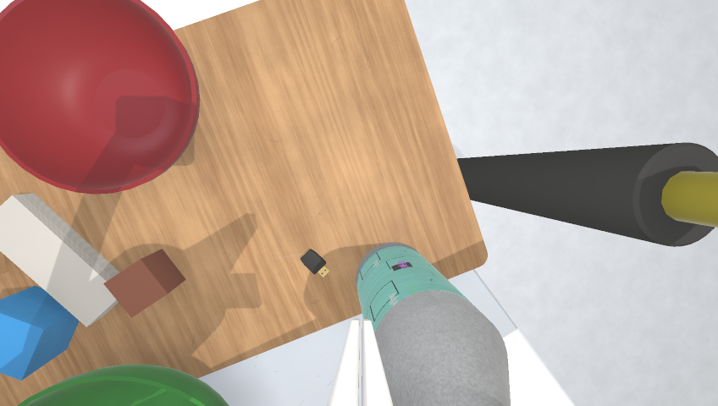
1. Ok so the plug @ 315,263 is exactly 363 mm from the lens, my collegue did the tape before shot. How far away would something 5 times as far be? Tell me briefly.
It works out to 1815 mm.
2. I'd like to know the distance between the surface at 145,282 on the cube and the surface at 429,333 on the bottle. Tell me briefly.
It comes to 272 mm.
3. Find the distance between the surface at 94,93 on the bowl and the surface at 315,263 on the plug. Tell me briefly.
It comes to 275 mm.
